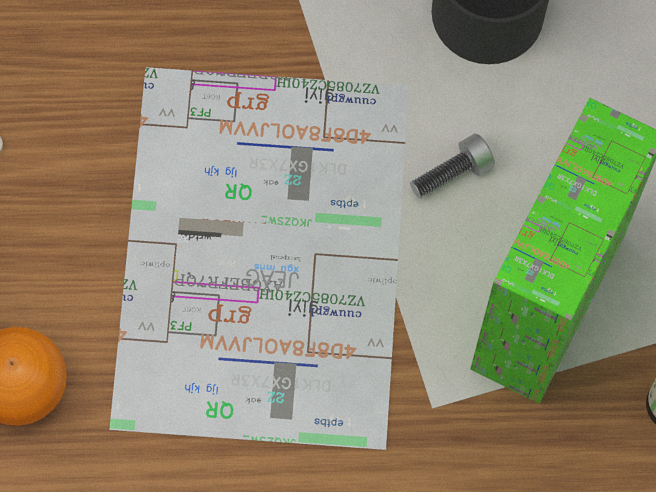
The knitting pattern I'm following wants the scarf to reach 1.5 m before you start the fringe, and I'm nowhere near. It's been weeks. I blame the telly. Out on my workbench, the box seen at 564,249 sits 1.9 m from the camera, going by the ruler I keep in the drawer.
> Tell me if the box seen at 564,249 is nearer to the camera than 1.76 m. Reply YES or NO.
NO.
